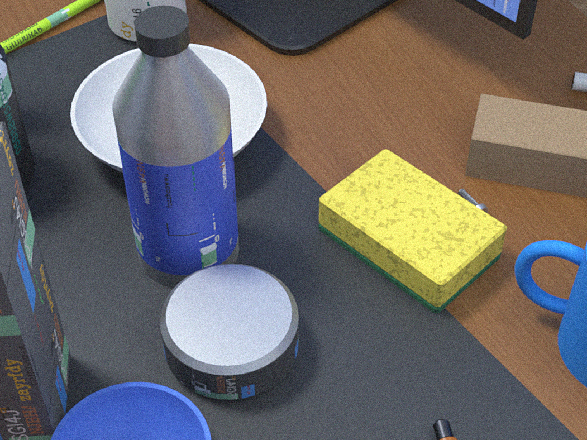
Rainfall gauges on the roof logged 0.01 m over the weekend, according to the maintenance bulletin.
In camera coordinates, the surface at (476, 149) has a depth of 0.732 m.
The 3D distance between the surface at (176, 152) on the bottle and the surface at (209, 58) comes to 0.227 m.
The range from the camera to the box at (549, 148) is 0.718 m.
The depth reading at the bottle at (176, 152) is 0.588 m.
